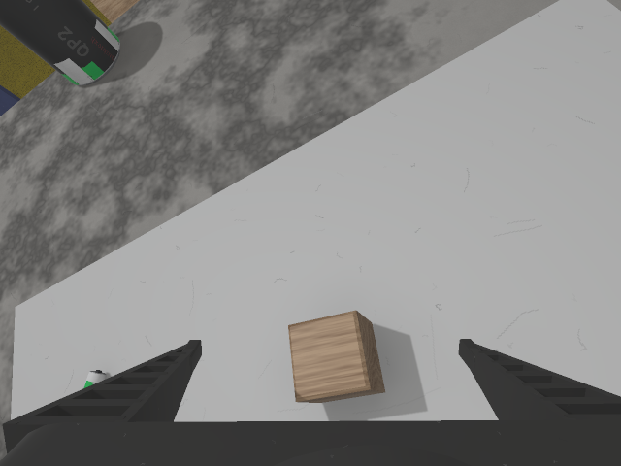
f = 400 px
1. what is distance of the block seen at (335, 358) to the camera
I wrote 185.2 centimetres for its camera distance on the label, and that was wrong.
~17.6 centimetres
